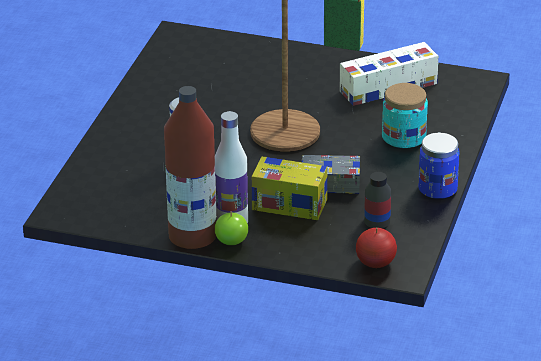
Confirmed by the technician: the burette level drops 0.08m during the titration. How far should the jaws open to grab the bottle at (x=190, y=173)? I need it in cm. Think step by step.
Depth ≈ 367.8 cm
Edge pixels: (165, 168), (215, 166)
Size in pixels = √((215 - 165)² + (168 - 166)²) = 50 px
Focal length ≈ 2080 px
Actual size = depth × size in pixels / focal length = 367.8 × 50 / 2080 = 8.8 cm
